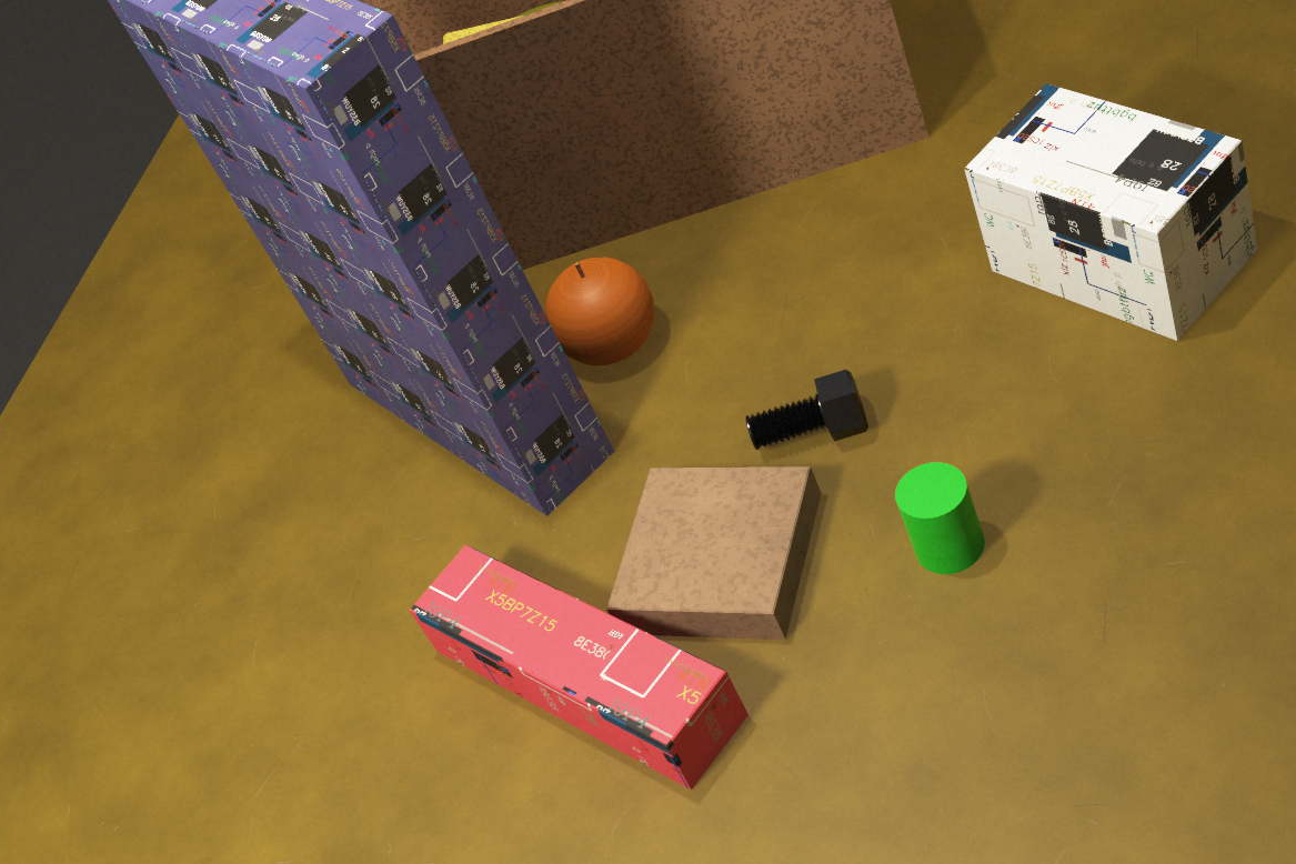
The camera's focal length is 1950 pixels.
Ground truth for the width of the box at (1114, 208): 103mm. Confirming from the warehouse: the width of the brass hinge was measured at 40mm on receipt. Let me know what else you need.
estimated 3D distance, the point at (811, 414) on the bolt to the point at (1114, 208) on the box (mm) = 185
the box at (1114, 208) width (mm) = 103
